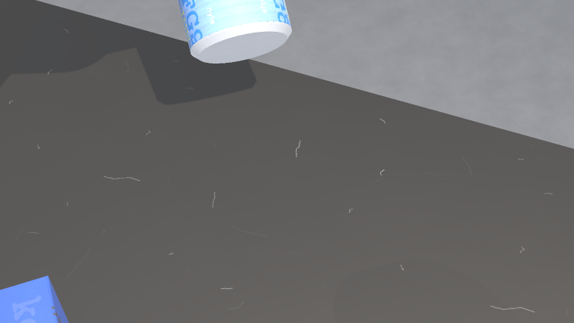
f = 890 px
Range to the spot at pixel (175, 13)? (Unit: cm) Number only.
182.7
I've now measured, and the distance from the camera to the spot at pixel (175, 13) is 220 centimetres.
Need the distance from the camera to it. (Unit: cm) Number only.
220
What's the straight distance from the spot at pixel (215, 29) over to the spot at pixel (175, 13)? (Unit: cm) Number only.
158.8
